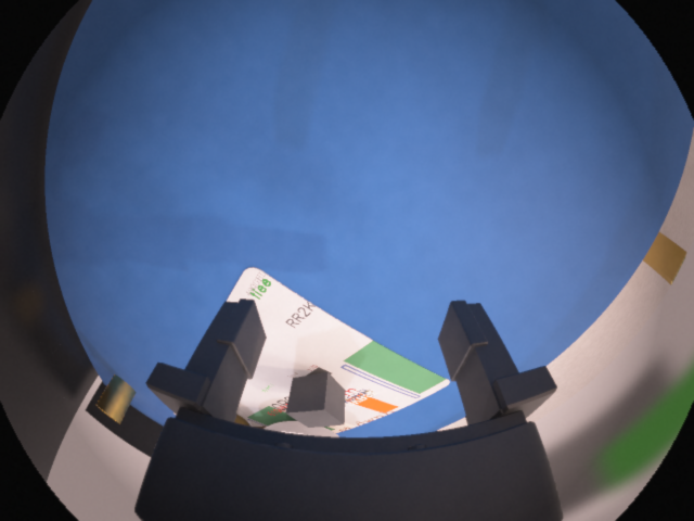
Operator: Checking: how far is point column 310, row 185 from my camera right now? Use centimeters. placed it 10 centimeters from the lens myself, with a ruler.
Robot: 10
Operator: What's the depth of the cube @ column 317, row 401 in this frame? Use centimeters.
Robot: 14.7
